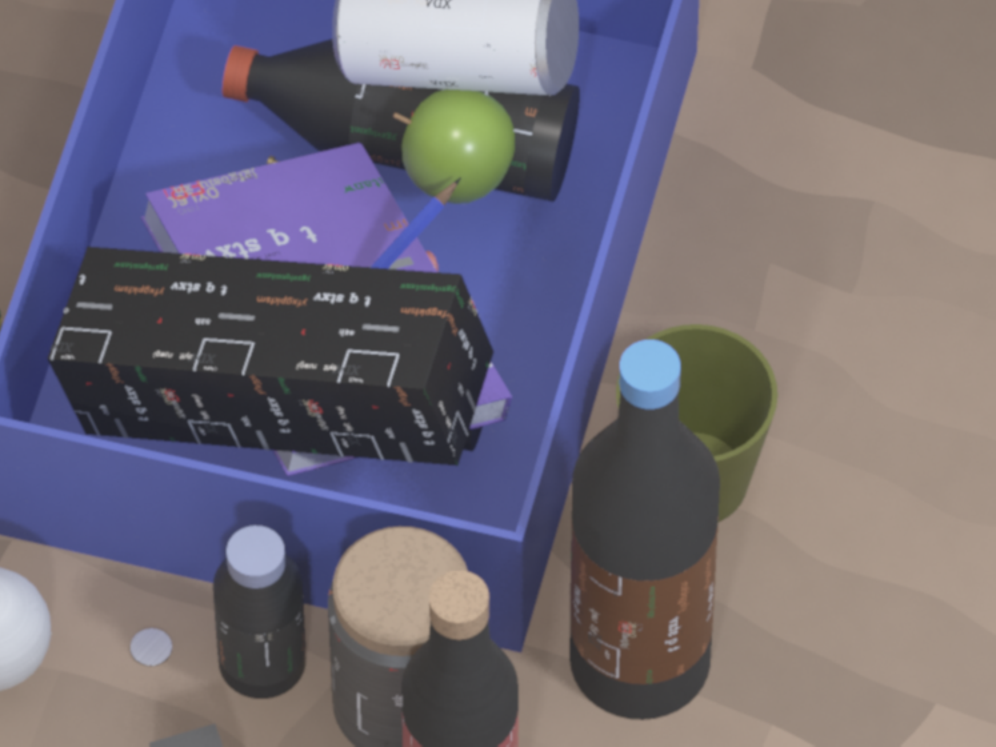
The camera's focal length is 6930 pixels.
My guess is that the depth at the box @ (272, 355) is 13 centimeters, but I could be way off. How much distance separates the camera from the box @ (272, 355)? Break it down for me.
Actual size ≈ 22.9 cm
Edge pixels: (55, 336), (487, 372)
Size in pixels = √((487 - 55)² + (372 - 336)²) = 433 px
Depth = focal length × actual size / size in pixels = 6930 × 22.9 / 433 = 366.5 cm
